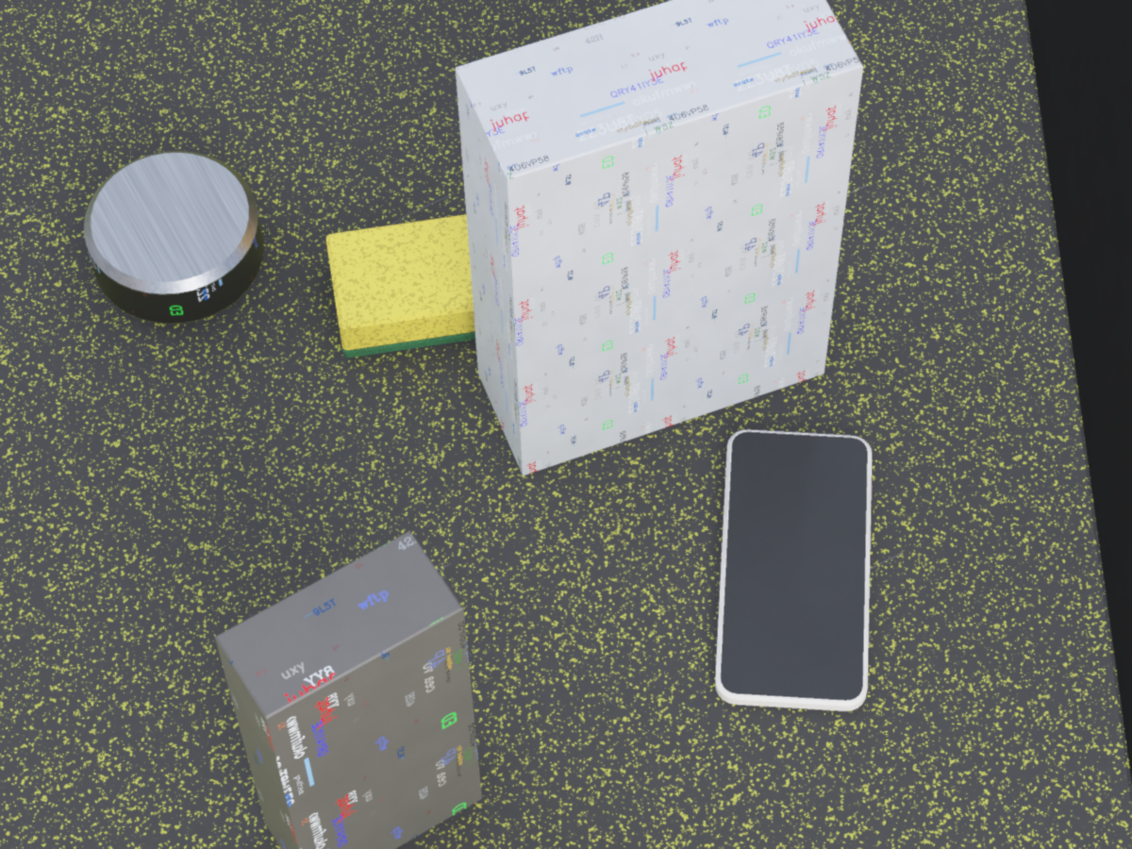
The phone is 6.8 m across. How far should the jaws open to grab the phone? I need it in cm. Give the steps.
6.8 m can't be right, so I'll go by the picture.
Distance from the camera ≈ 127.3 cm
Endpoints: (722, 566), (869, 574)
Apparent size = √((869 − 722)² + (574 − 566)²) = 147 px
Focal length ≈ 2770 px
Physical size = distance from the camera × apparent size ÷ focal length = 127.3 × 147 ÷ 2770 = 6.8 cm
